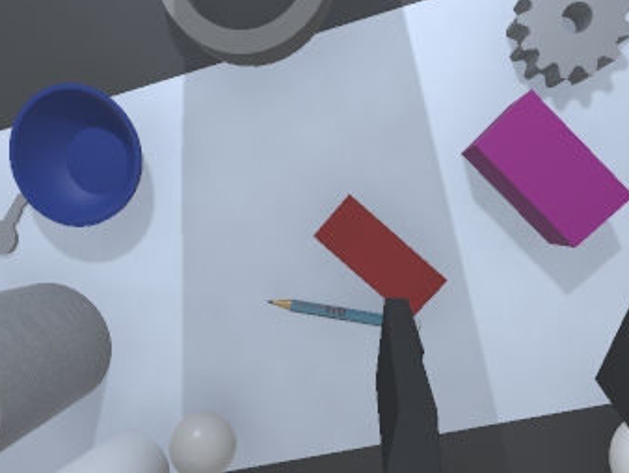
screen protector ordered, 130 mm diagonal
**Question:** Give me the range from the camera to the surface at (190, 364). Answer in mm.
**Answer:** Approx. 317 mm.

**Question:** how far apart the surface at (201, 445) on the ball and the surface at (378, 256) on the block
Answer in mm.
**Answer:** Approx. 156 mm.

